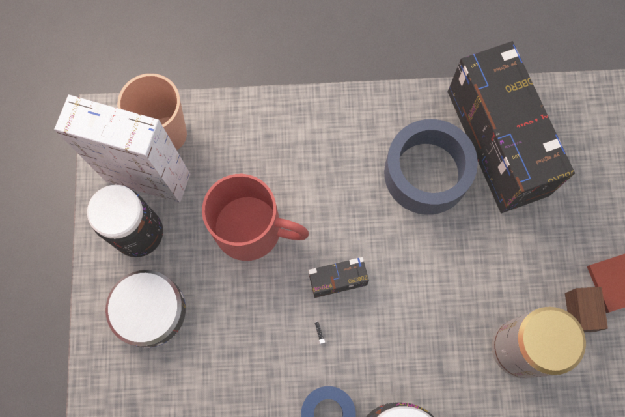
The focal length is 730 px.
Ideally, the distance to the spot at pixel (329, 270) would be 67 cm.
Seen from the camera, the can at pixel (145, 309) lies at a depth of 80.8 cm.
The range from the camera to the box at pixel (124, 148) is 70.4 cm.
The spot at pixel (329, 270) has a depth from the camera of 81.6 cm.
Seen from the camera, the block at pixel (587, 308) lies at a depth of 79.8 cm.
